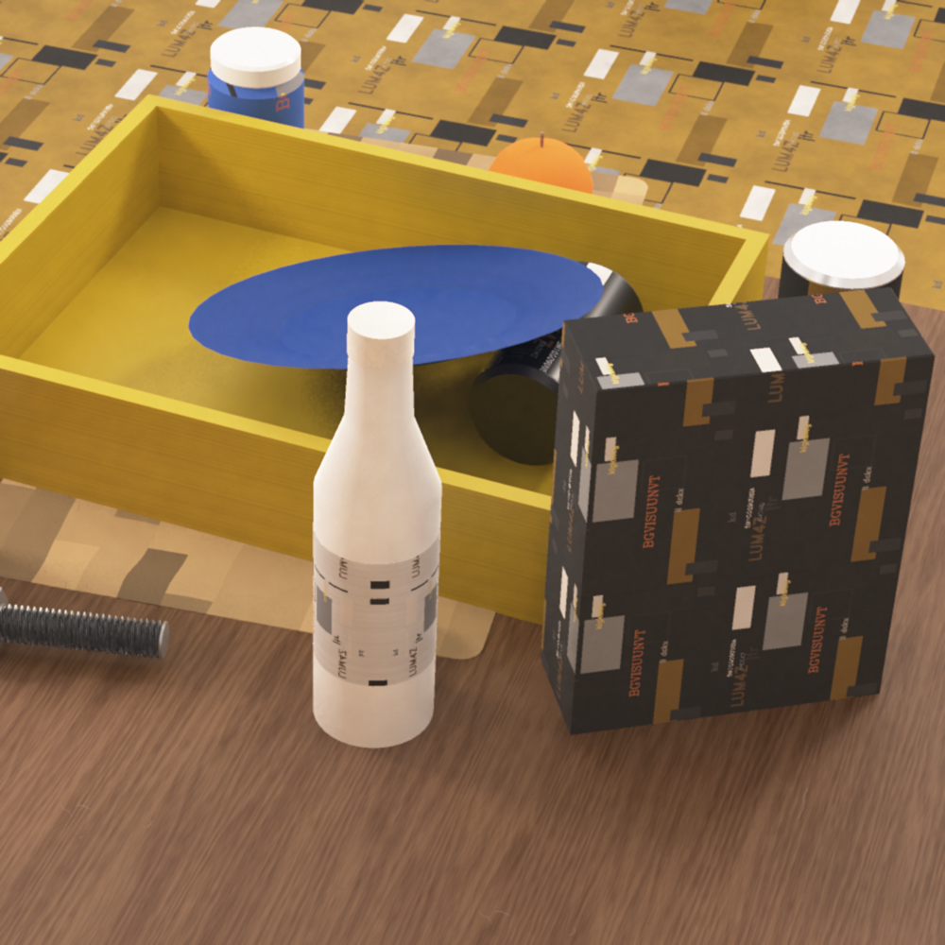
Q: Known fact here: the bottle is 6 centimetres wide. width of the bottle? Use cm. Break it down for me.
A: True size ≈ 6.0 cm, as given
No estimate is needed, so the answer is 6.0 cm.
